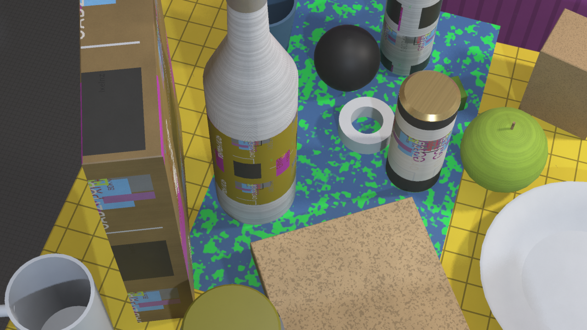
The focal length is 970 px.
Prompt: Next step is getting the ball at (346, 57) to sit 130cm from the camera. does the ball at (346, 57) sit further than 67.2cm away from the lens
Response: Yes

